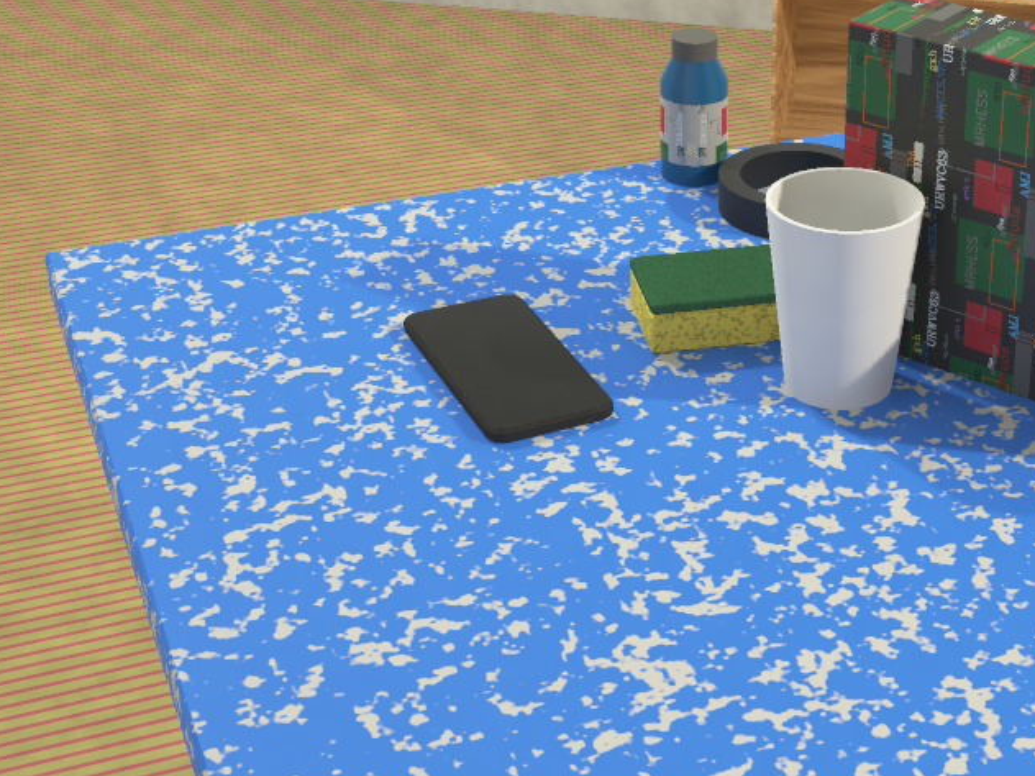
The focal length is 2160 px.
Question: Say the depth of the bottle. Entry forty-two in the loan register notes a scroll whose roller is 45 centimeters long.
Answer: ~140.9 centimeters

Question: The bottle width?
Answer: ~4.3 centimeters

